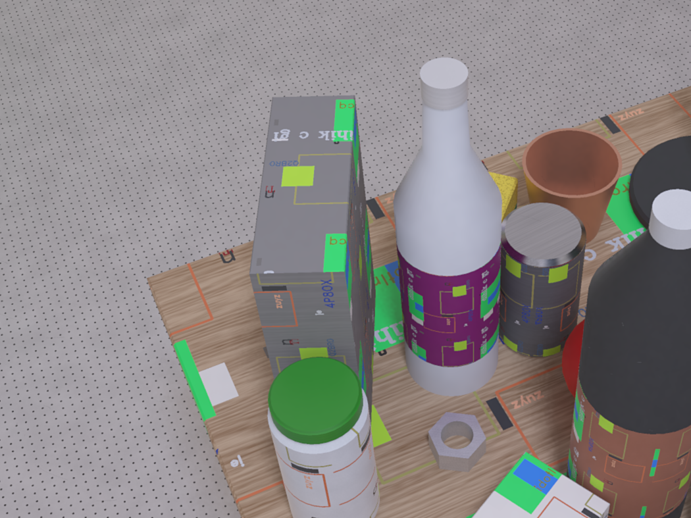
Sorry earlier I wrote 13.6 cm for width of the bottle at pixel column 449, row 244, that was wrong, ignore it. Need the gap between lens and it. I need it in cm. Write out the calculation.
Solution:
Actual size ≈ 7.3 cm
Opposite edges: (395, 226), (501, 226)
Size in the image = 501 - 395 = 106 px
Focal length ≈ 1130 px
Depth = focal length × actual size / size in the image = 1130 × 7.3 / 106 = 77.8 cm
